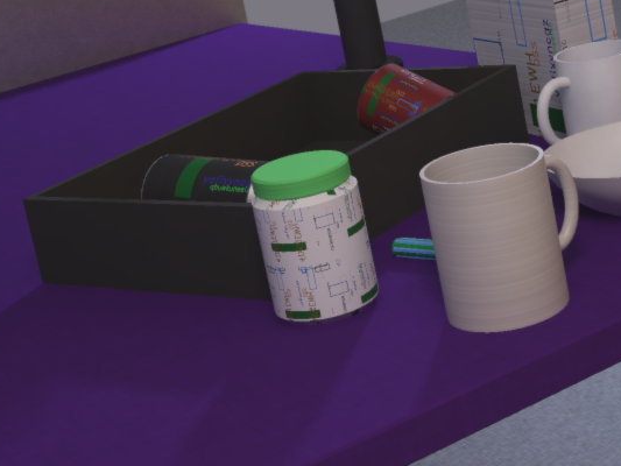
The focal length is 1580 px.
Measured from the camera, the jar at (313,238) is 1106 mm away.
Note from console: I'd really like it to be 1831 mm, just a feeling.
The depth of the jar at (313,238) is 1106 mm.
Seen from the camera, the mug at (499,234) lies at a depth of 1038 mm.
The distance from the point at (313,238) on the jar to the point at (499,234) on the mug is 144 mm.
